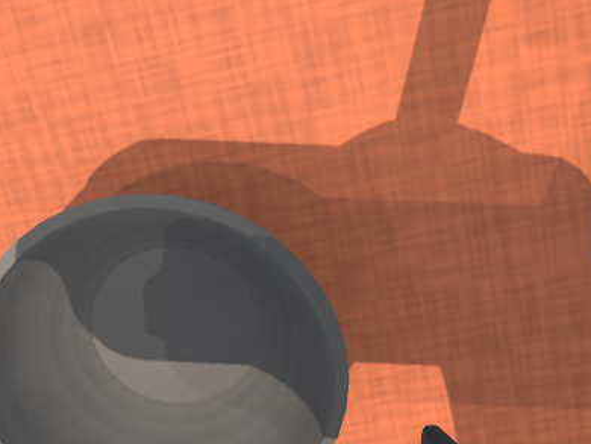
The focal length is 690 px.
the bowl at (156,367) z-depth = 19 cm.
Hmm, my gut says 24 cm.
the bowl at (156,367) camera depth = 19 cm.
